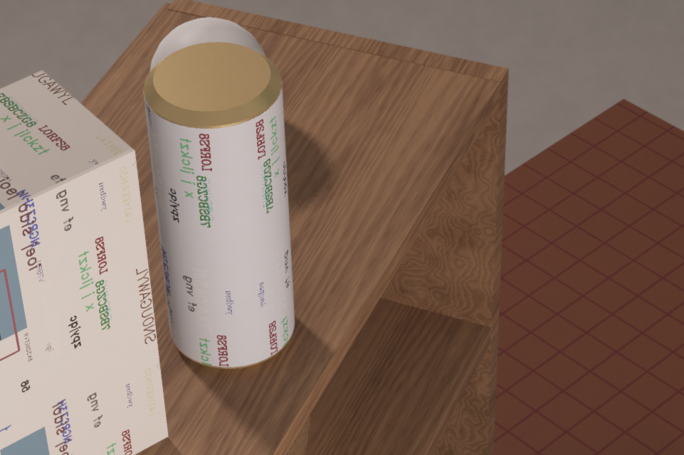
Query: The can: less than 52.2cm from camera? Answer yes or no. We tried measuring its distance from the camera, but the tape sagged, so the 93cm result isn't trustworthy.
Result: No.
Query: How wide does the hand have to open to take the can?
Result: 5.2cm, roughly.
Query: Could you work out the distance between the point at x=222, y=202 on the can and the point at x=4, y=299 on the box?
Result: Looks like 10.4cm.
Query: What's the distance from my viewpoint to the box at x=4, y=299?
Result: Approximately 70.9cm.
